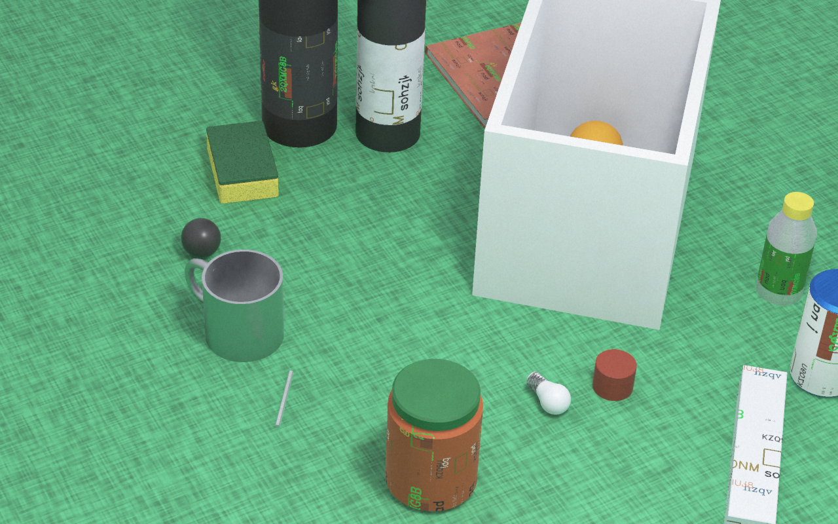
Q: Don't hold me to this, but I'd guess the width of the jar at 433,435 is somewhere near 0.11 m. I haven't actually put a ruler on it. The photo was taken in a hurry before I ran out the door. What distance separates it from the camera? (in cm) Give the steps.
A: True size ≈ 8.5 cm
Edges: (387, 433), (480, 437)
Size in pixels = √((480 - 387)² + (437 - 433)²) = 93 px
Focal length ≈ 1830 px
Depth = focal length · true size / size in pixels = 1830 · 8.5 / 93 = 167.3 cm
